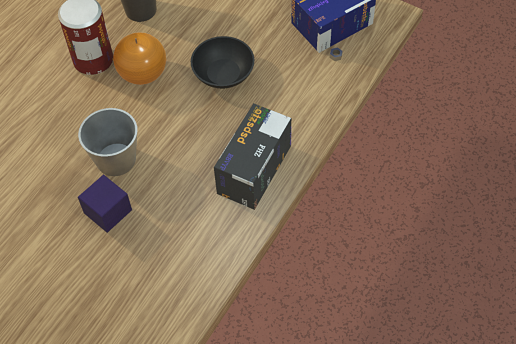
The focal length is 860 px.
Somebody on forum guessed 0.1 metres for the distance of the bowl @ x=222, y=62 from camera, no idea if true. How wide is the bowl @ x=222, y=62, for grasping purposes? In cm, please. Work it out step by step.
Depth ≈ 139.3 cm
Endpoints: (190, 62), (254, 62)
Size in the image = 254 - 190 = 64 px
True size = depth × size in the image / focal length = 139.3 × 64 / 860 = 10.4 cm
